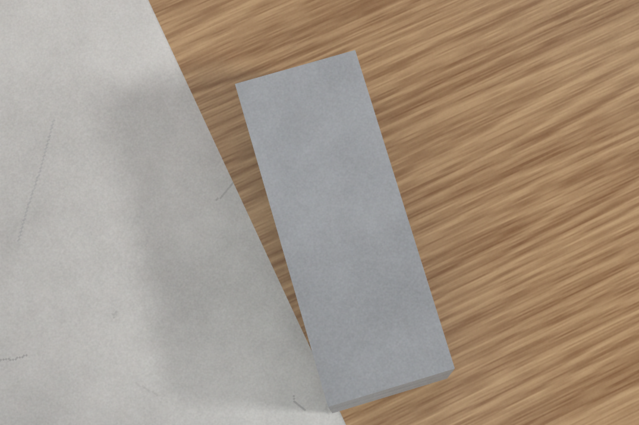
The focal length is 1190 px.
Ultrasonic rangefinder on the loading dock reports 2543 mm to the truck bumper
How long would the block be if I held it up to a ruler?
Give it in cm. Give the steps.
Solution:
Distance ≈ 36.0 cm
Endpoints: (298, 66), (393, 394)
Apparent size = √((393 - 298)² + (394 - 66)²) = 341 px
Actual size = distance · apparent size / focal length = 36.0 · 341 / 1190 = 10.3 cm
